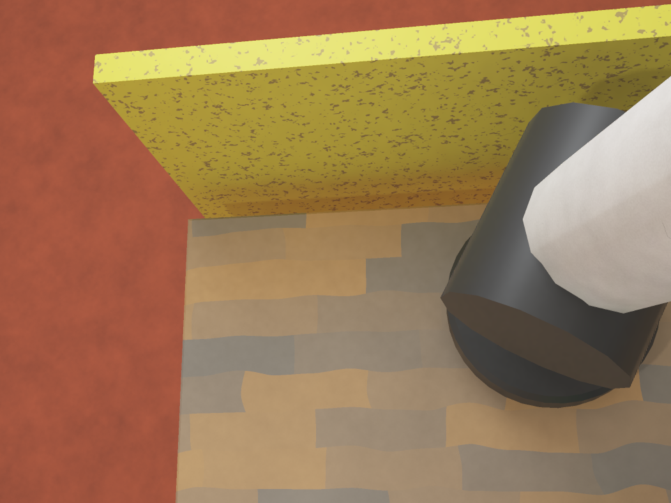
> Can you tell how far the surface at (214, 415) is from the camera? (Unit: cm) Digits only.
61.6
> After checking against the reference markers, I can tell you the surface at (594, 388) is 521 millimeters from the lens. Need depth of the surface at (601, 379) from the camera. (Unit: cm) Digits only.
42.8
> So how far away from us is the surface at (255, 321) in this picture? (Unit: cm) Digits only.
59.5
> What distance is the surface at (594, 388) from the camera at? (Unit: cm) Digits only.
52.1
